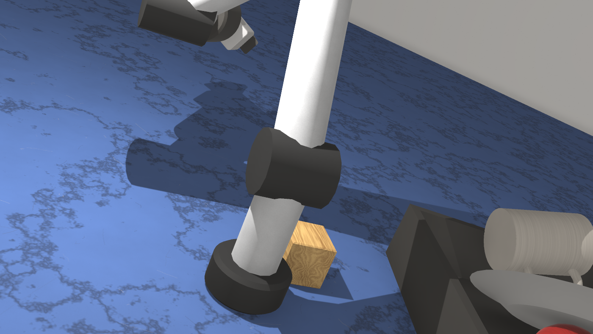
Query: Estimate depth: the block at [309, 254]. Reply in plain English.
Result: 59.4 centimeters or so.
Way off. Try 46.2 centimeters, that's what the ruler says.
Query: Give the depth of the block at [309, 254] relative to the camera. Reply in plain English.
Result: I'll go with the given 46.2 centimeters.
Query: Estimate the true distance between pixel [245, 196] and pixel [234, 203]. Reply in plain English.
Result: It comes to 2.5 centimeters.
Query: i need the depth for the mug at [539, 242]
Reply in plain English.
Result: Depth: 52.3 centimeters.
